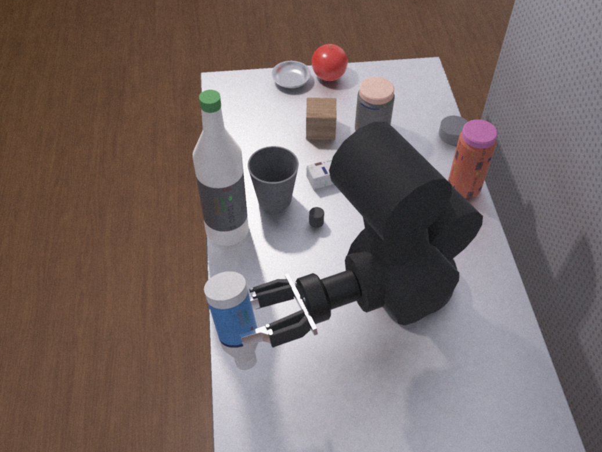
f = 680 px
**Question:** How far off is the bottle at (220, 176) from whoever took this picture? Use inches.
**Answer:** 40.5 inches

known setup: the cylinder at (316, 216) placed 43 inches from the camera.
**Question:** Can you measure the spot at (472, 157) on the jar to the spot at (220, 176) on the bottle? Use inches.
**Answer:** 15.9 inches

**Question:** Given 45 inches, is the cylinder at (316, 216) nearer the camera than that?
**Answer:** Yes

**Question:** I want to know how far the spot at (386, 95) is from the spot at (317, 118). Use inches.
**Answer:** 5.1 inches

